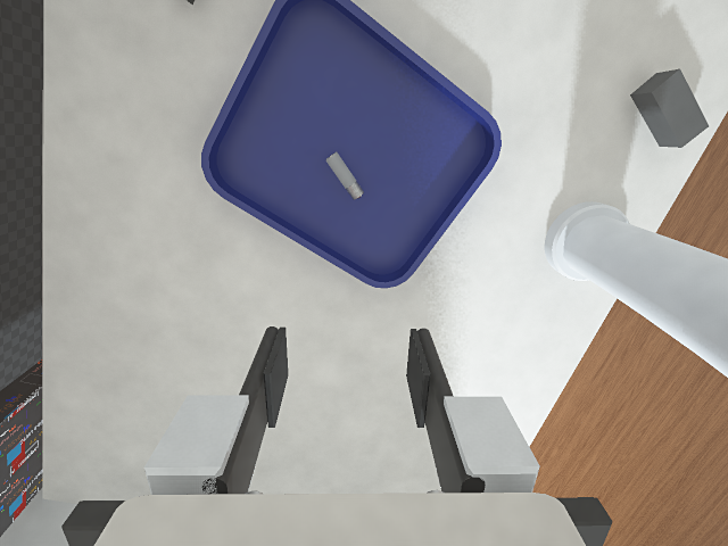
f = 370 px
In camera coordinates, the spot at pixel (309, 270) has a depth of 17 in.
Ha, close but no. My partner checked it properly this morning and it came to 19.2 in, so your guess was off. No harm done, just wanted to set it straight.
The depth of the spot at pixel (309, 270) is 19.2 in.
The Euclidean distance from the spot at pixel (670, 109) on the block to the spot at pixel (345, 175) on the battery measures 14.3 in.
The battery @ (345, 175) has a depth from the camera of 16.8 in.
